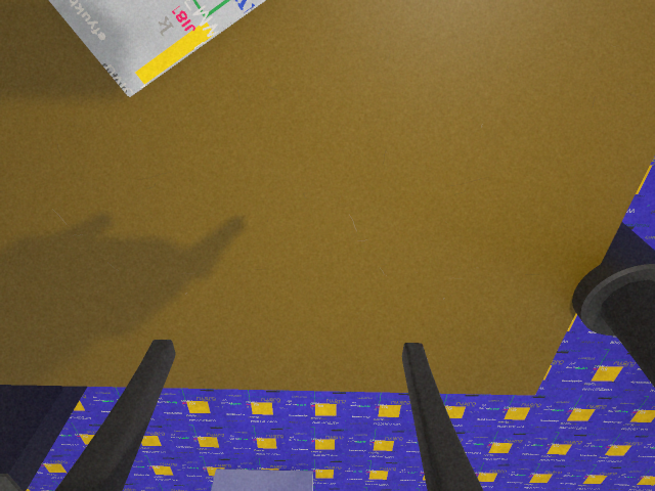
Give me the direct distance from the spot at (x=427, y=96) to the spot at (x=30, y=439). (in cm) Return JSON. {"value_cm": 110.5}
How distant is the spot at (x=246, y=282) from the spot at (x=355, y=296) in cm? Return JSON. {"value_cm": 10.8}
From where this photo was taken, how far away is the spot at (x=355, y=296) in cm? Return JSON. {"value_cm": 39.9}
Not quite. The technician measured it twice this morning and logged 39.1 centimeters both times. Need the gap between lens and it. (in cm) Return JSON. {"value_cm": 39.1}
